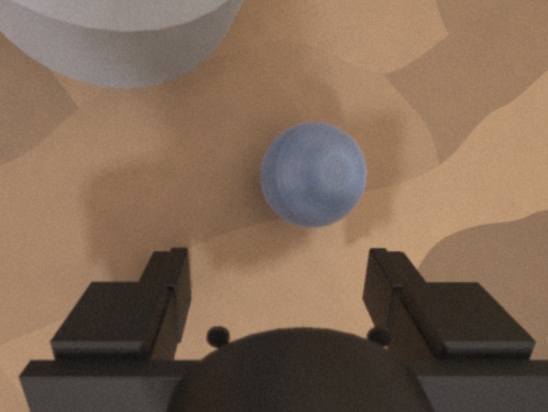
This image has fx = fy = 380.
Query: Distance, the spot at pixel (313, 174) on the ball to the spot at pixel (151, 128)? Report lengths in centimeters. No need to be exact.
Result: 7 cm
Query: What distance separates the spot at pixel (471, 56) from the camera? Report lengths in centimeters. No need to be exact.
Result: 20 cm
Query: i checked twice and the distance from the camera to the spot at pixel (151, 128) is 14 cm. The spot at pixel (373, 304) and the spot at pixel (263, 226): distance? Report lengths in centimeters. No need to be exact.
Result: 5 cm
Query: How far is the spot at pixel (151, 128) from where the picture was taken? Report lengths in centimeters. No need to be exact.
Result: 14 cm
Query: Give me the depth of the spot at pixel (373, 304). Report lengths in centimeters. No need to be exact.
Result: 13 cm
